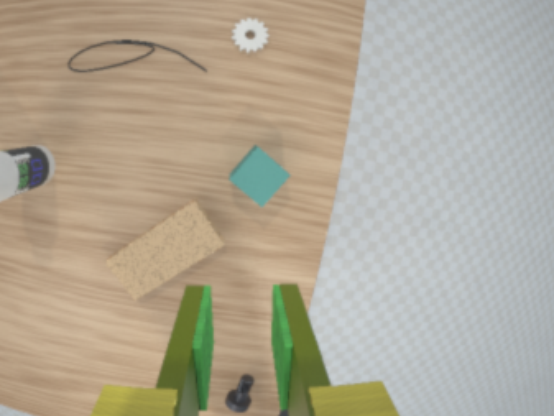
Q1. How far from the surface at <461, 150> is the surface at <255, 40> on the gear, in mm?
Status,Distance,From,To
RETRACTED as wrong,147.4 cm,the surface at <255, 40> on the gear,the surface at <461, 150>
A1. 1301 millimetres

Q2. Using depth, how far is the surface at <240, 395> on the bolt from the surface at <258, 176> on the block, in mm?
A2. 313 millimetres

